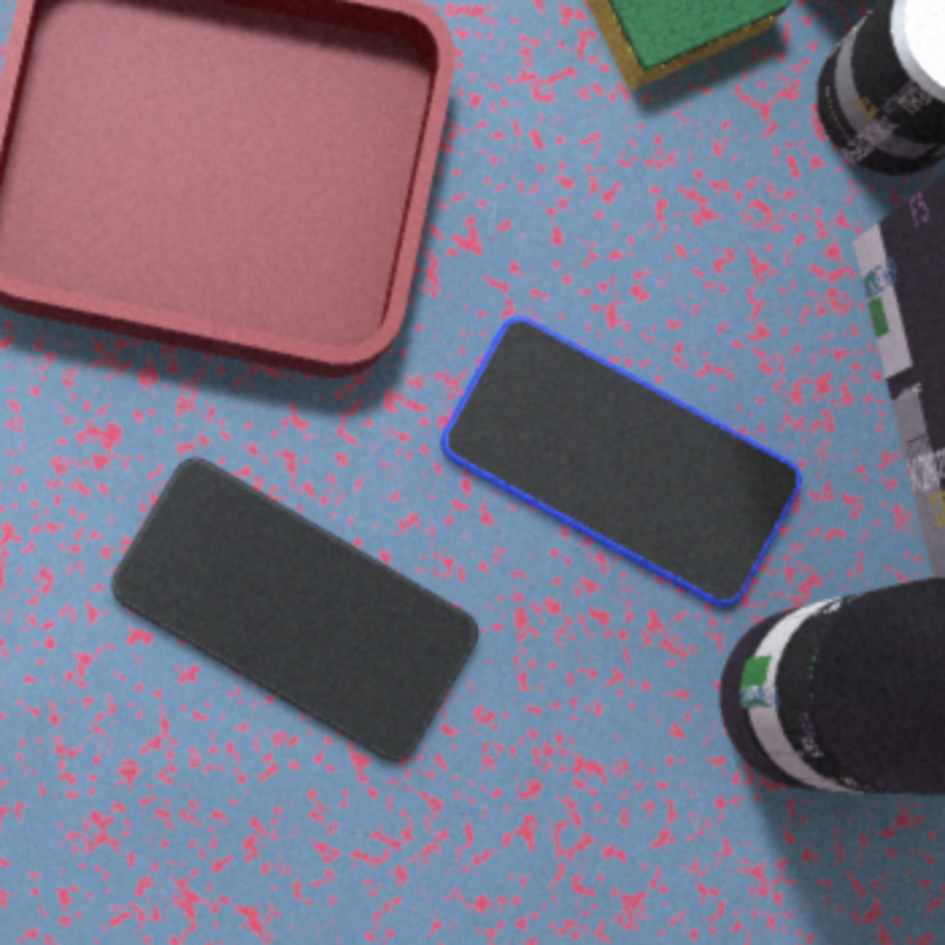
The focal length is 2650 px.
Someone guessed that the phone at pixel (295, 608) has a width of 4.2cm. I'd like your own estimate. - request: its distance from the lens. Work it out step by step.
Real size ≈ 6.9 cm
Edge pixels: (254, 679), (337, 537)
Size in the image = √((337 - 254)² + (679 - 537)²) = 164 px
Depth = focal length × real size / size in the image = 2650 × 6.9 / 164 = 111.5 cm
